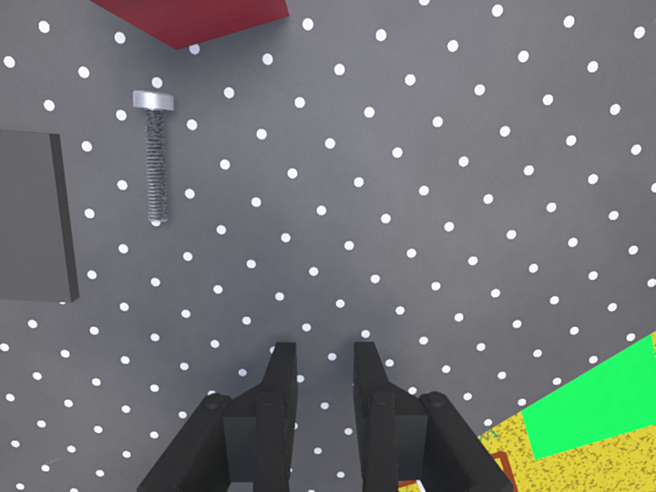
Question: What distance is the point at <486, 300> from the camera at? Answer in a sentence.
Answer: In camera coordinates, the point at <486, 300> has a depth of 14.5 centimeters.

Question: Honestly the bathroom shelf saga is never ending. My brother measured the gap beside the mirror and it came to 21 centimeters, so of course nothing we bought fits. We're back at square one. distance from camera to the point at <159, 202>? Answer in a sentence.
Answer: The distance between the lens and the point at <159, 202> is 12.6 centimeters.

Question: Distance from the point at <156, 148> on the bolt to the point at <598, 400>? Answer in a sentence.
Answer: The straight-line distance between the point at <156, 148> on the bolt and the point at <598, 400> is 19.4 centimeters.

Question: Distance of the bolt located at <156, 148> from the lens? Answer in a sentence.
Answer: Relative to the camera, the bolt located at <156, 148> sits at a depth of 12.1 centimeters.

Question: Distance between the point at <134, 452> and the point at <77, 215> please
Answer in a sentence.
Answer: The Euclidean distance from the point at <134, 452> to the point at <77, 215> measures 10.2 centimeters.

